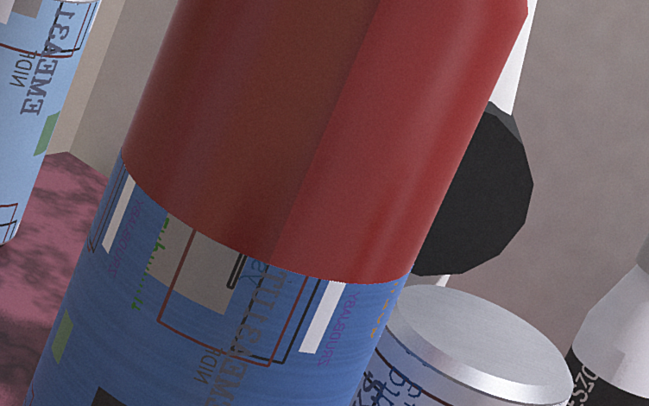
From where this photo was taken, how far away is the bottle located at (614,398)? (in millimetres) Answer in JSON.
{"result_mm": 719}
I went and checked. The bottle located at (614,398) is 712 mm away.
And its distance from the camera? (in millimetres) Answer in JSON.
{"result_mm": 712}
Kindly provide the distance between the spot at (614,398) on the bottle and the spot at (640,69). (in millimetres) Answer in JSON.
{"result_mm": 157}
